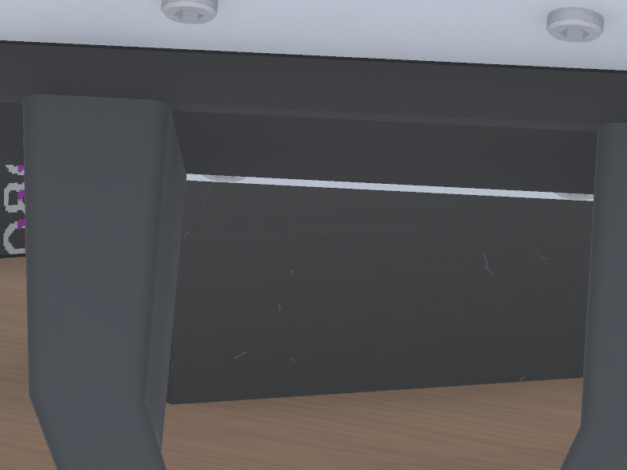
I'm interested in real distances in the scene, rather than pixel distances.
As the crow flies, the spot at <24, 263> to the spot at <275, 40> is 53.8 cm.
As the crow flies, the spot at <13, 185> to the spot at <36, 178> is 54.5 cm.
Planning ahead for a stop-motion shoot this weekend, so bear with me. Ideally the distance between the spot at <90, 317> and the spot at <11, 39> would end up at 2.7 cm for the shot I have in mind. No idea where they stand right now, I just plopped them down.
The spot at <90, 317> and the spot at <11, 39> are 2.8 cm apart.
